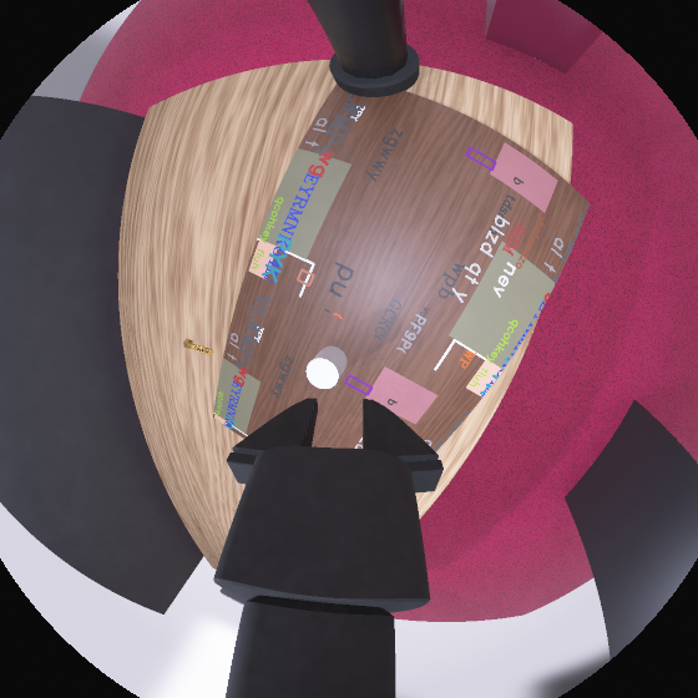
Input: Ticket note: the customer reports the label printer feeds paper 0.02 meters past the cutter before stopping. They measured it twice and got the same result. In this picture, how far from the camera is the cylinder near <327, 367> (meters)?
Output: 0.228 meters.
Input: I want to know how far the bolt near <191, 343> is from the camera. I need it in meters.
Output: 0.298 meters.
